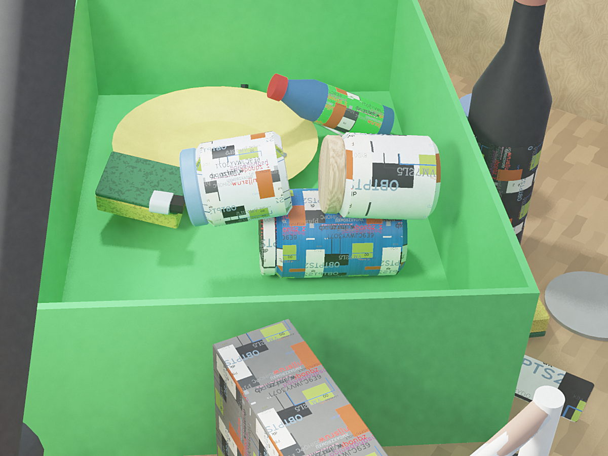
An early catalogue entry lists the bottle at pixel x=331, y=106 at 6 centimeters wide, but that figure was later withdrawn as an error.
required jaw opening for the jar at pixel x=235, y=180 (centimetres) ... 9
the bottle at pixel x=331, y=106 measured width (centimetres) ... 5
